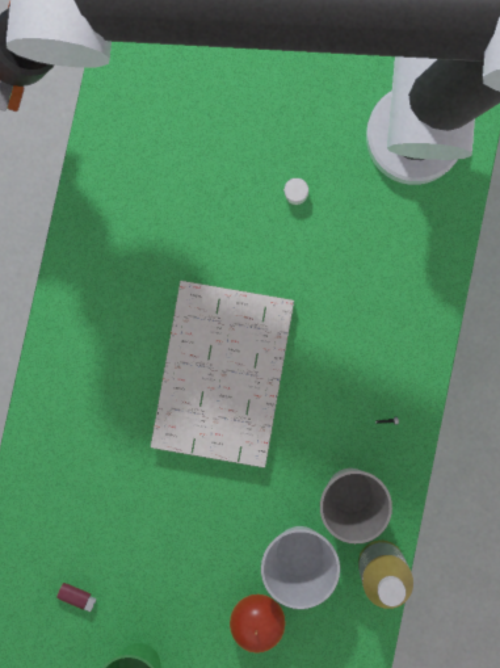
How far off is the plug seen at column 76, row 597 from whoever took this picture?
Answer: Approximately 1.252 m
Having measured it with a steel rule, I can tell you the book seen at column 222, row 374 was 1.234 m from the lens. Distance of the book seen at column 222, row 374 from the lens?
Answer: 1.234 m
